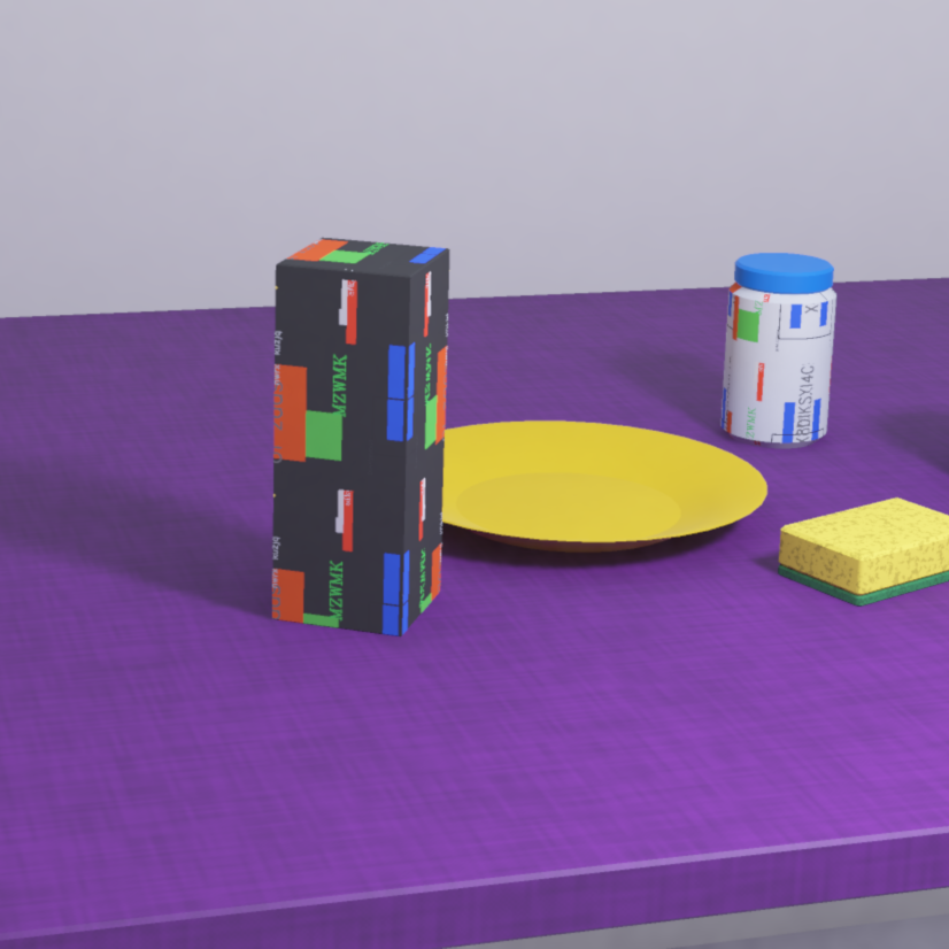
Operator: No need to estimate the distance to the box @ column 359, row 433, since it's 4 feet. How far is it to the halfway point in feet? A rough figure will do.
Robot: 2 feet
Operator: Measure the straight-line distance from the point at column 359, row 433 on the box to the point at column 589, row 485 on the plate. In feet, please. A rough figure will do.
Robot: 1 foot
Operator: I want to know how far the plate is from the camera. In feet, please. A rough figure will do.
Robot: 5 feet
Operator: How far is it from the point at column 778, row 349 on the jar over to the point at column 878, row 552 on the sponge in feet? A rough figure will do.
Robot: 1 foot
